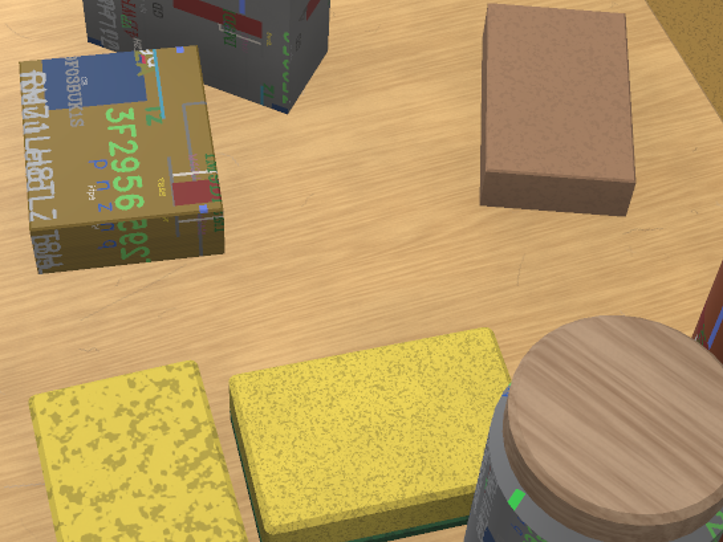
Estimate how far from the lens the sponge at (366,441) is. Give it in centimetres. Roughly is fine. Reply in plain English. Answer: The depth is 52 centimeters.
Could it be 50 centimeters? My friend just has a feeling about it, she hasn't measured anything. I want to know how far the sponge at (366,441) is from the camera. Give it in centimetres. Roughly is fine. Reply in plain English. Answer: Approximately 52 centimeters.
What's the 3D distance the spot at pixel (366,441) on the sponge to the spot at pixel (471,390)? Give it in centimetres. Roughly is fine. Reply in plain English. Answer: Somewhere around 4 centimeters.
